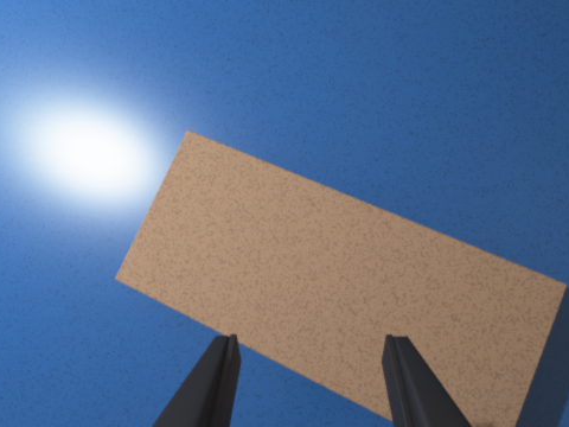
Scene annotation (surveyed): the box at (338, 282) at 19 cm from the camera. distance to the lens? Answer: From what you told me, 19 cm.
